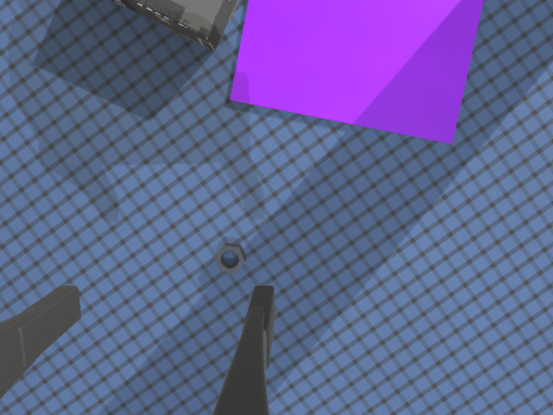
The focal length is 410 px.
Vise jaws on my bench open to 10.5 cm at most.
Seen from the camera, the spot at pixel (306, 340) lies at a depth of 20.8 cm.
